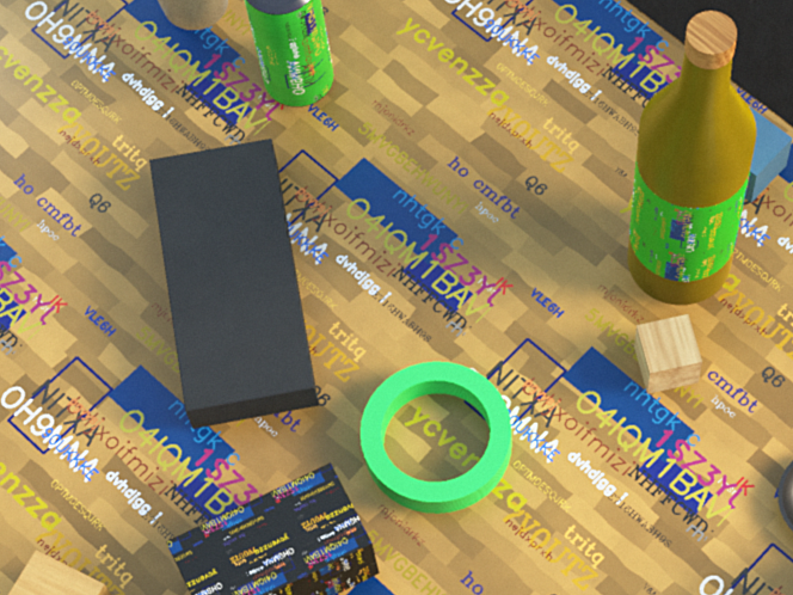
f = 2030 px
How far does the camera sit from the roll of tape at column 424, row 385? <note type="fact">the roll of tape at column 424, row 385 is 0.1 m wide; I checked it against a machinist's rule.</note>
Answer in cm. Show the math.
True size ≈ 10.0 cm (as stated)
Edges: (361, 437), (511, 437)
Apparent size = 511 - 361 = 150 px
Distance from the camera = focal length · true size / apparent size = 2030 · 10.0 / 150 = 135.3 cm
